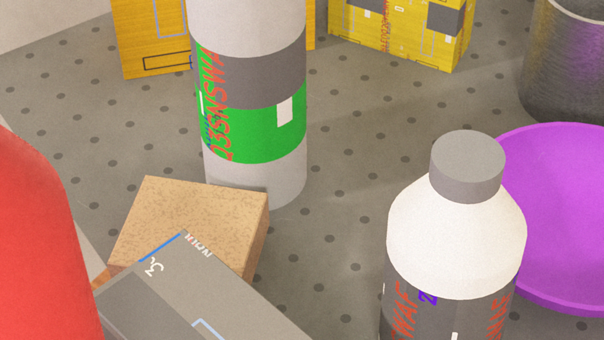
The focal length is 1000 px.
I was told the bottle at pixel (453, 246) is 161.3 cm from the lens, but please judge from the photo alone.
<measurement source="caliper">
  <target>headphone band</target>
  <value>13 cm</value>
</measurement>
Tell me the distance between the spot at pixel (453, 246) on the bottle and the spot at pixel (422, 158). 19.2 cm
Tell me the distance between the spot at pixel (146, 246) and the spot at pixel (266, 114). 9.3 cm
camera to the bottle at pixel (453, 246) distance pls 41.2 cm
